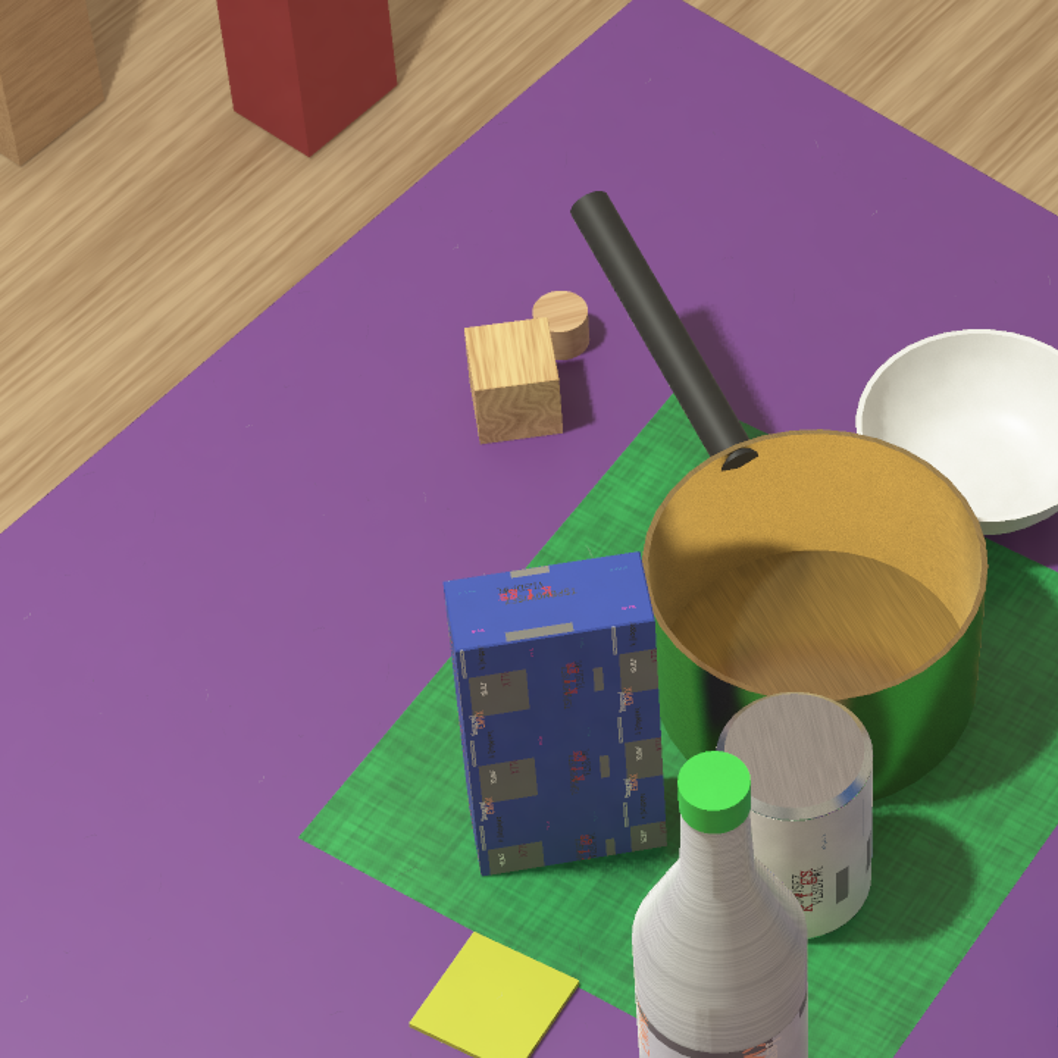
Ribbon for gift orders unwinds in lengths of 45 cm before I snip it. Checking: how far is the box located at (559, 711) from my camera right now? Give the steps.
Real size ≈ 9.4 cm
Opposite edges: (460, 725), (659, 702)
Apparent size = √((659 − 460)² + (725 − 702)²) = 200 px
Focal length ≈ 4210 px
Depth = focal length × real size ÷ apparent size = 4210 × 9.4 ÷ 200 = 197.9 cm
